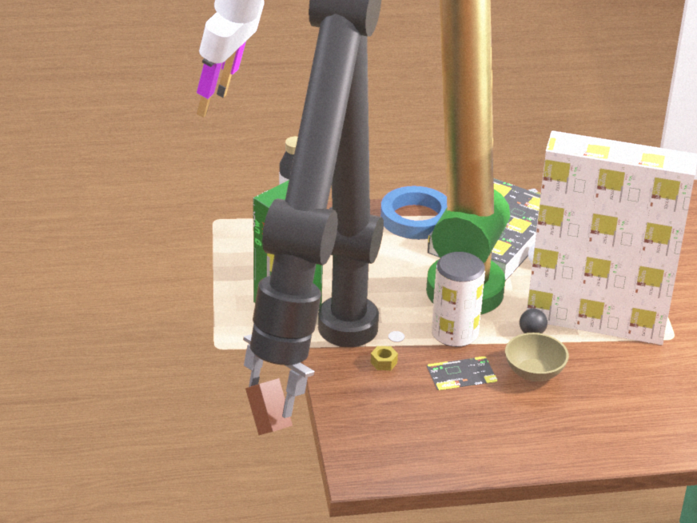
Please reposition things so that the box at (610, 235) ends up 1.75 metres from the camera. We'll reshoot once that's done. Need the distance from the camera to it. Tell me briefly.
Close to 2.23 metres.
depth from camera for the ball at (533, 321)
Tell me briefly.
It's roughly 2.3 metres from the lens.
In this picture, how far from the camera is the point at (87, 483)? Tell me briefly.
Estimated at 3.2 metres.
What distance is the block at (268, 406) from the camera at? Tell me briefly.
It's roughly 1.97 metres from the lens.
